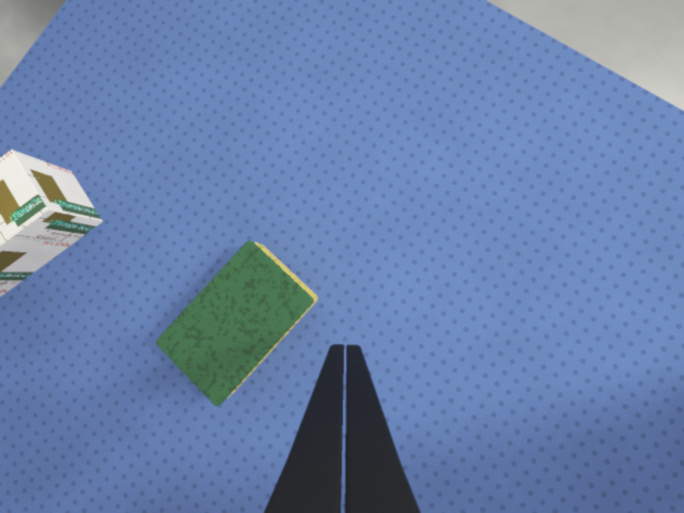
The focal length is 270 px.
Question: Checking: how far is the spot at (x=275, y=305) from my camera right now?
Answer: Roughly 18.6 cm.

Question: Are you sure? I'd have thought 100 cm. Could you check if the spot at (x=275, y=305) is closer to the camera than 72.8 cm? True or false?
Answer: True

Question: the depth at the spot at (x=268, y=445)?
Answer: The spot at (x=268, y=445) sits about 20.3 cm away.

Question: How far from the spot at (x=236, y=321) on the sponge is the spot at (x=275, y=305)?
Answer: About 2.9 cm.

